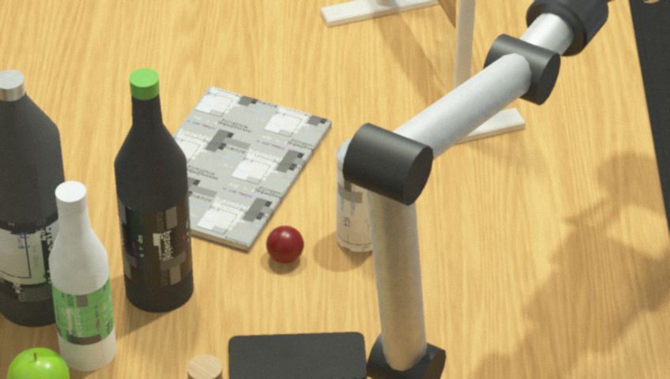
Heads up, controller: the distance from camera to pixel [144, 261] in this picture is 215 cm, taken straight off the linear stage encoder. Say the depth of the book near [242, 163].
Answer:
237 cm.
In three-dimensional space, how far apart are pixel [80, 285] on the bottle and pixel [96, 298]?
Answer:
I get 3 cm.
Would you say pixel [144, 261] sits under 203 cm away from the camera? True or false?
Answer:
False.
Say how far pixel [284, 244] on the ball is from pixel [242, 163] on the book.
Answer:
It comes to 17 cm.
